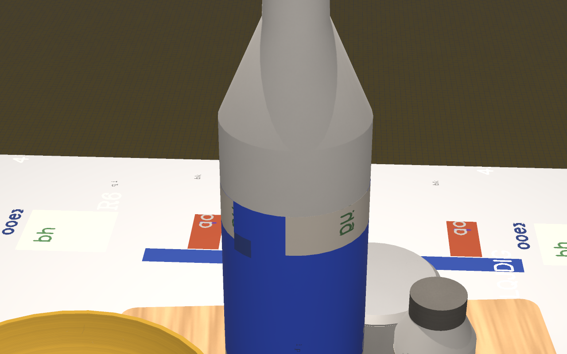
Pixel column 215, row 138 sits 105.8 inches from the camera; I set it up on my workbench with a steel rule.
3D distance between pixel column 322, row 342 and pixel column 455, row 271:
8.2 inches
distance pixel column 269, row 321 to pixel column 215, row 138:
82.9 inches
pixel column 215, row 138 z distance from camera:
105.8 inches
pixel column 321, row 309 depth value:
23.2 inches
